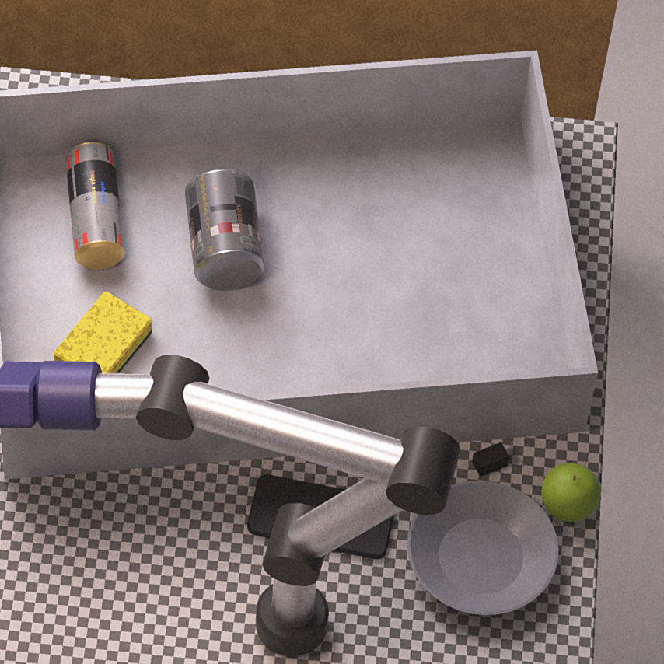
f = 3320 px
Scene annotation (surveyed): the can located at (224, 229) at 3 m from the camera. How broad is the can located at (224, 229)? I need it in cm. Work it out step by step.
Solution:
Distance from the camera ≈ 300.0 cm (given)
Endpoints: (190, 233), (259, 225)
Apparent size = √((259 - 190)² + (233 - 225)²) = 69 px
True size = distance from the camera · apparent size / focal length = 300.0 · 69 / 3320 = 6.2 cm
